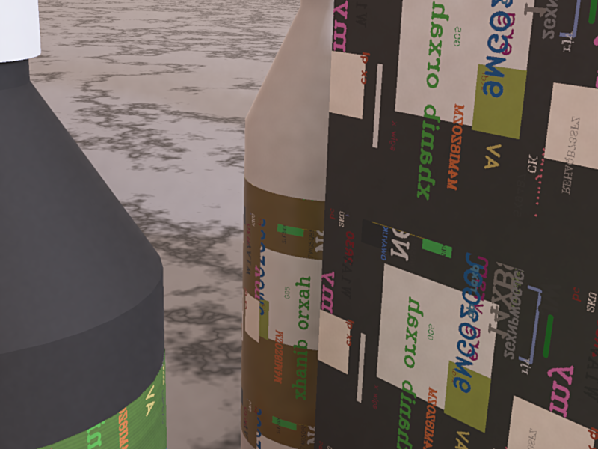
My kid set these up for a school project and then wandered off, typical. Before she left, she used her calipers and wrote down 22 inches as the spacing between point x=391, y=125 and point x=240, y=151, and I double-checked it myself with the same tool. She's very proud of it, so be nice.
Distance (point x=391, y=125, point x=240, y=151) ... 22 inches
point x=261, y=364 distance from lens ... 10 inches
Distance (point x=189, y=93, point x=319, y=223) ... 33 inches
